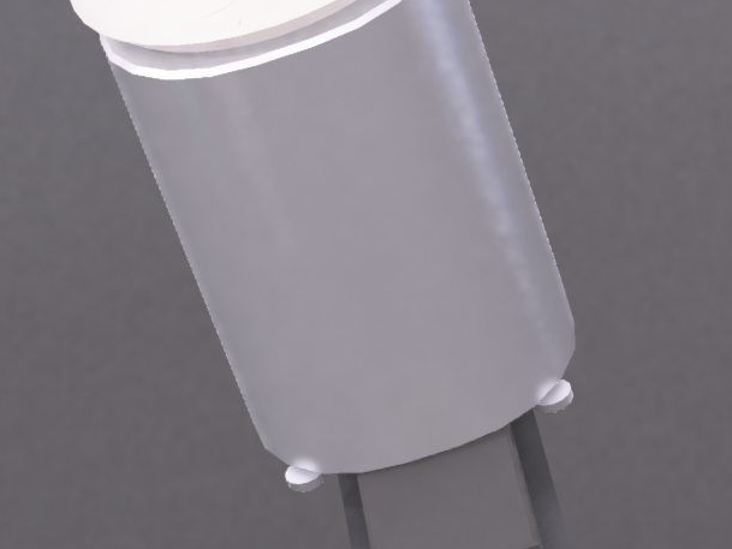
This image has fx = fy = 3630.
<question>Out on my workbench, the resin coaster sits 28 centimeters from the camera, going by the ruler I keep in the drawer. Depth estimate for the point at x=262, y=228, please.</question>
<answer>40.6 centimeters.</answer>
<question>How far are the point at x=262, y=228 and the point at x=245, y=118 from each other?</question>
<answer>1.5 centimeters.</answer>
